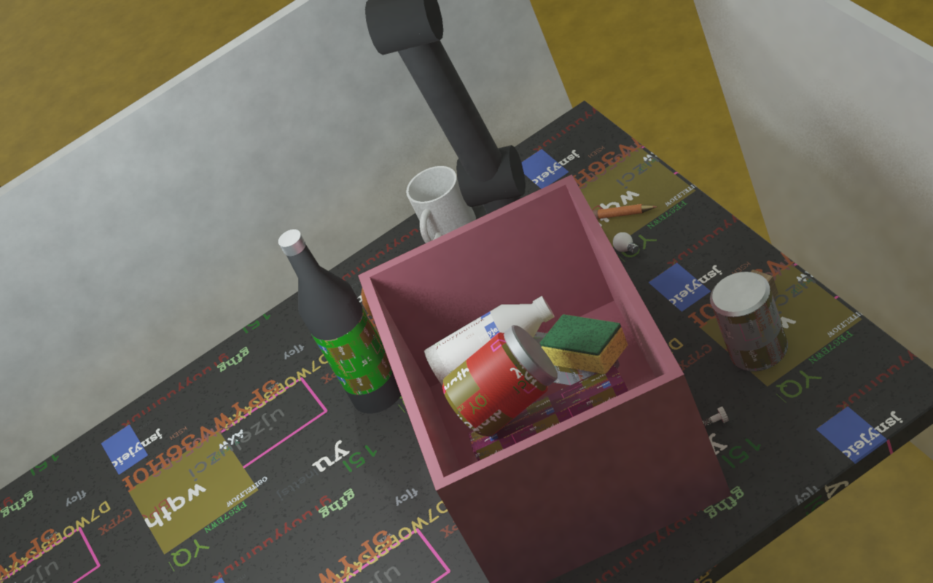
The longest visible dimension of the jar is 0.4 feet.
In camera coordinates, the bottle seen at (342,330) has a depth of 7.4 feet.
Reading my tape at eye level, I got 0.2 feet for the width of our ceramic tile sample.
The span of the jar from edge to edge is 0.3 feet.
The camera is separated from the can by 6.9 feet.
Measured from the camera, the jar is 6.5 feet away.
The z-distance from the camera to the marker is 8 feet.
